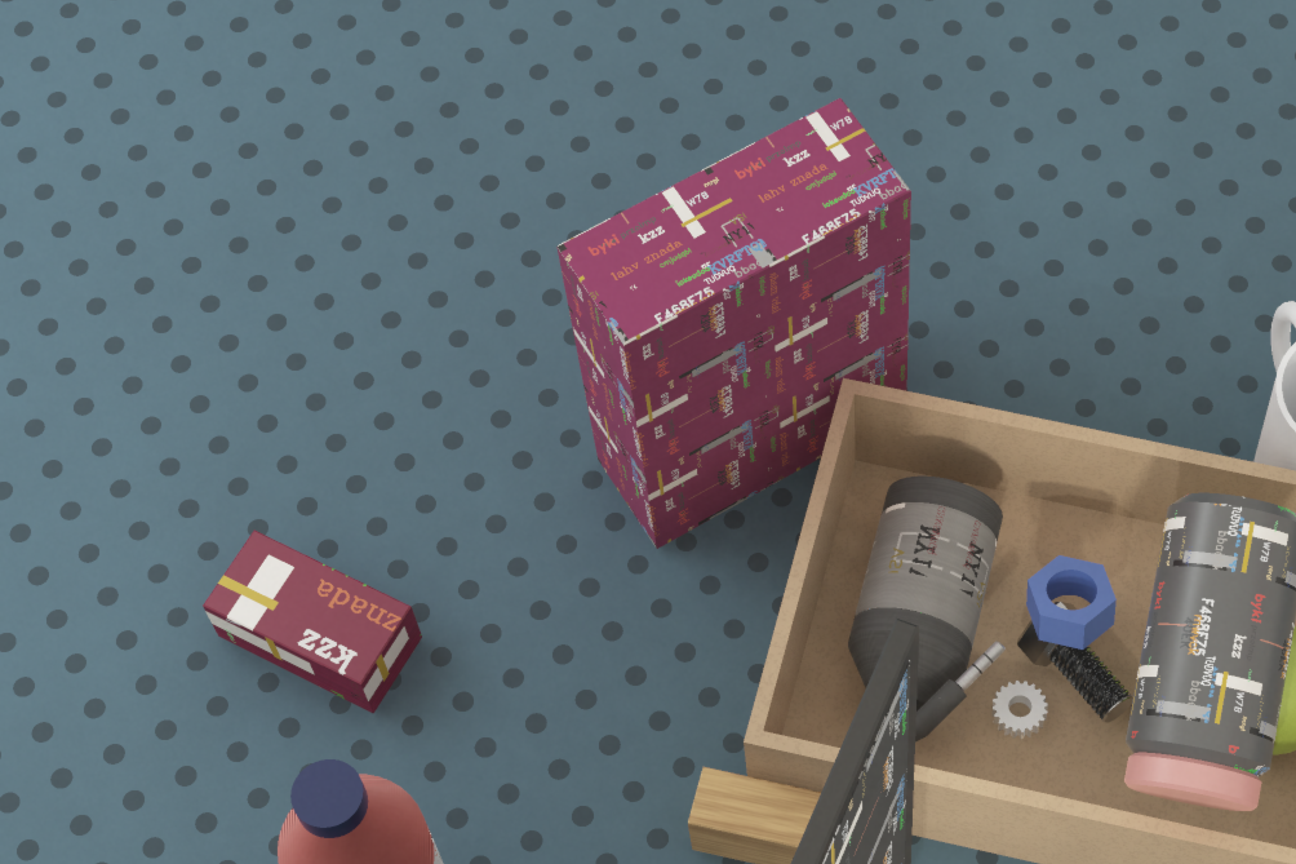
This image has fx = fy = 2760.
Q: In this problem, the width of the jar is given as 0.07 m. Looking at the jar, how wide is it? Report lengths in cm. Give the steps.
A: Actual size = 7.0 cm (given)
No estimate is needed, so the answer is 7.0 cm.
